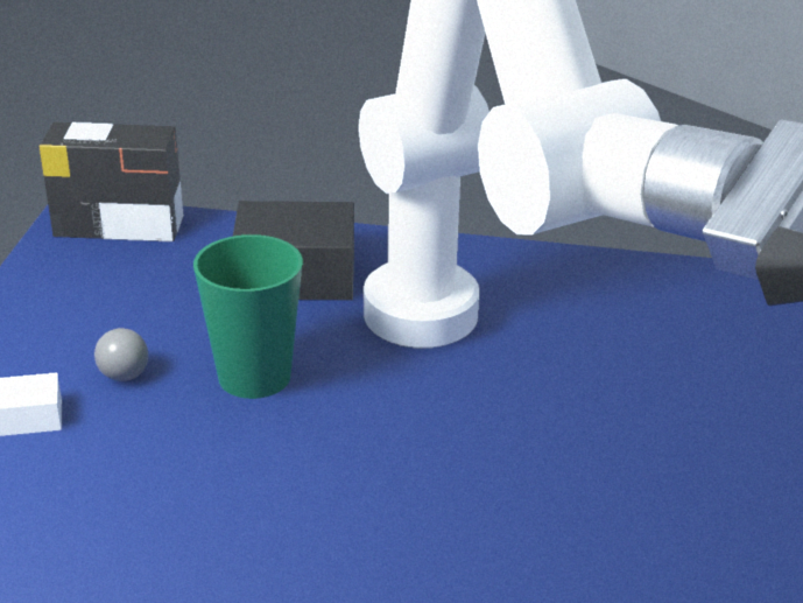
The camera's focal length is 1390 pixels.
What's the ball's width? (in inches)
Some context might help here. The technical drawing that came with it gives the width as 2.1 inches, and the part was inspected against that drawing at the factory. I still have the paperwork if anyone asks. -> 2.1 inches
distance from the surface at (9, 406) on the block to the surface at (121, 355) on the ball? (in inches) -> 4.9 inches
